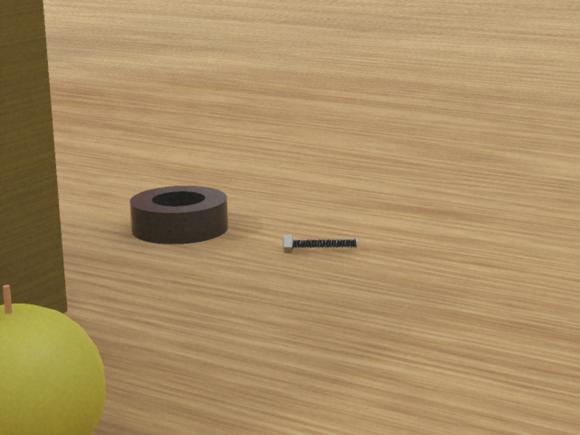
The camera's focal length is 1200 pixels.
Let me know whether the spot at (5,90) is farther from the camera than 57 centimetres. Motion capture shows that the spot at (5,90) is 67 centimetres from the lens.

yes

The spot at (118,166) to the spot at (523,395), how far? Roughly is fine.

approx. 55 centimetres

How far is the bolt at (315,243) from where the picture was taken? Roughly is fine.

approx. 83 centimetres

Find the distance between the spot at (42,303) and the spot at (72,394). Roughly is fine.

approx. 21 centimetres

